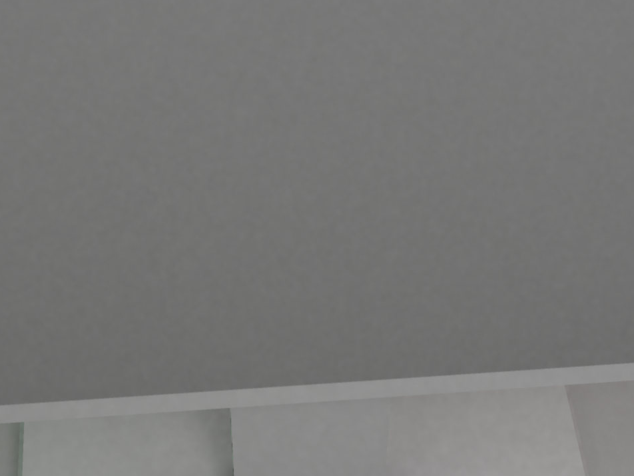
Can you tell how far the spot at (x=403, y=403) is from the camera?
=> Roughly 0.627 metres
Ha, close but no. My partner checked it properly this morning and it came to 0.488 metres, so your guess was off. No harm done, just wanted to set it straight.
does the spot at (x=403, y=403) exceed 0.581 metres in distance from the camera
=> Nope
